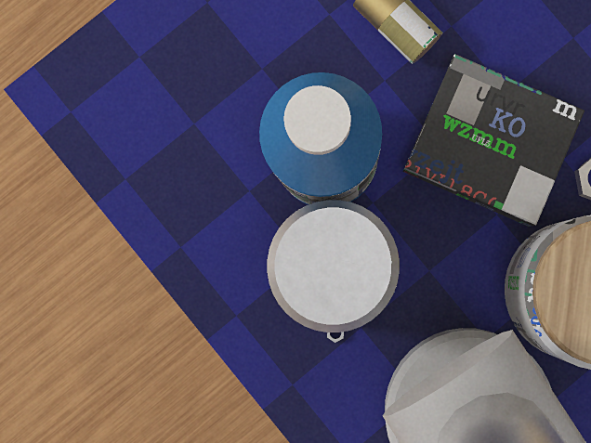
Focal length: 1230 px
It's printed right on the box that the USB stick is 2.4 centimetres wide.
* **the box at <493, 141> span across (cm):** 8.2
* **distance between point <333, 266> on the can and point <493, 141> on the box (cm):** 14.9
